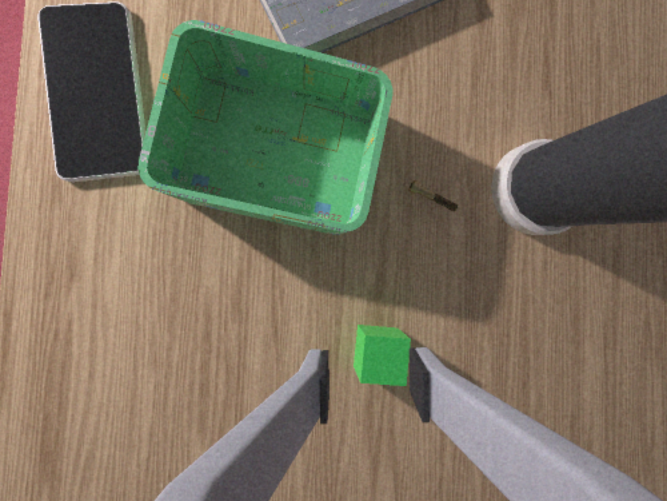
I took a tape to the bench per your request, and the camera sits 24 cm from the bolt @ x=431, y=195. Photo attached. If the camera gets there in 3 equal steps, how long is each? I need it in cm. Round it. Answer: 8
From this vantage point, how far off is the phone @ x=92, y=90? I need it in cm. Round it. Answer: 22
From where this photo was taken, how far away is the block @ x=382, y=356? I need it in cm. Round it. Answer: 22
